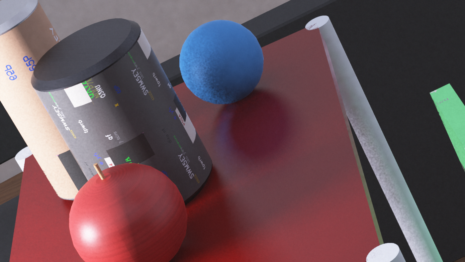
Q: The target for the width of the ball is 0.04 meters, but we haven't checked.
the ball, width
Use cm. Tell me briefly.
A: Just about 5.6cm.
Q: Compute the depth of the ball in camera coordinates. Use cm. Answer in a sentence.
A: Its depth is about 93.3cm.
